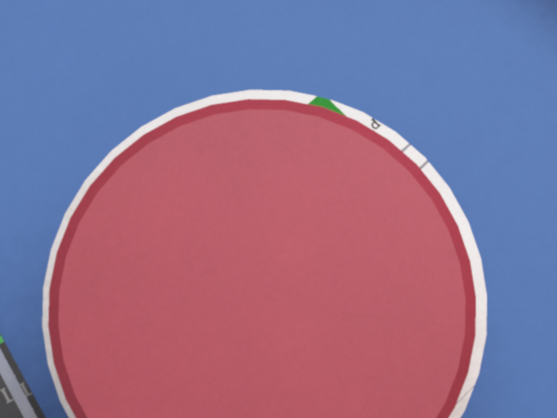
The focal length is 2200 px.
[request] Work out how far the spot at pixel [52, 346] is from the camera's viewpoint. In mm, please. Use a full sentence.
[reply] In camera coordinates, the spot at pixel [52, 346] has a depth of 382 millimetres.
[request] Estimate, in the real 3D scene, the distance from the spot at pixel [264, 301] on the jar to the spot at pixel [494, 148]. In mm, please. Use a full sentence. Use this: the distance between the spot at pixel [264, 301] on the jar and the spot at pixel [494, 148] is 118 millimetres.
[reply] The vector from the spot at pixel [264, 301] on the jar to the spot at pixel [494, 148] has a length of 118 millimetres.
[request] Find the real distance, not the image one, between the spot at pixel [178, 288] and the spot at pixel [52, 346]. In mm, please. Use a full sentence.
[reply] In the real scene, the spot at pixel [178, 288] and the spot at pixel [52, 346] are separated by 24 millimetres, point to point.
